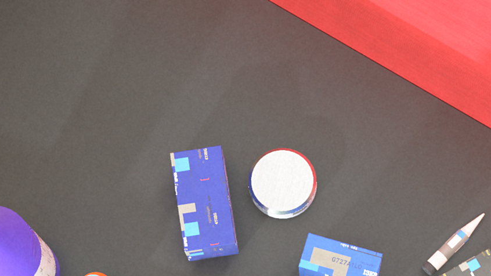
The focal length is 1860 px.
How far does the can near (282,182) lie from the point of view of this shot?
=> 2.32 m
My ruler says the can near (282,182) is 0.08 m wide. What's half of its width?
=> 0.04 m
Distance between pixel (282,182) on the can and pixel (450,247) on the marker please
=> 0.21 m
